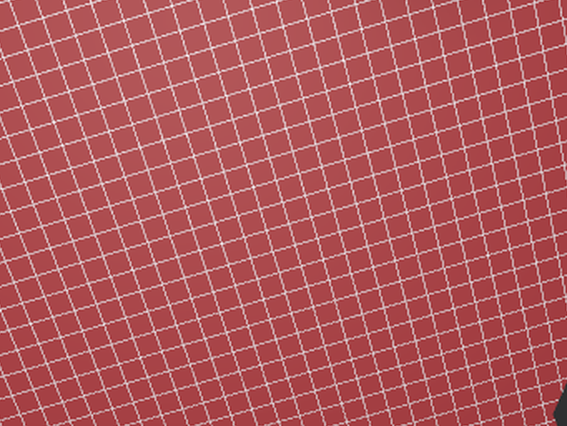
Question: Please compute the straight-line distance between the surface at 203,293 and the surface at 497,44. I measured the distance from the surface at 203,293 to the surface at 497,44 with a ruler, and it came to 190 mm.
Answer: Straight line: 190 mm.

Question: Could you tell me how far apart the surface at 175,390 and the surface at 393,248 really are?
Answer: It comes to 137 mm.

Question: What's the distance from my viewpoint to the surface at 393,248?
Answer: 368 mm.

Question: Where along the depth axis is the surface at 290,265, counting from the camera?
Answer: Depth: 364 mm.

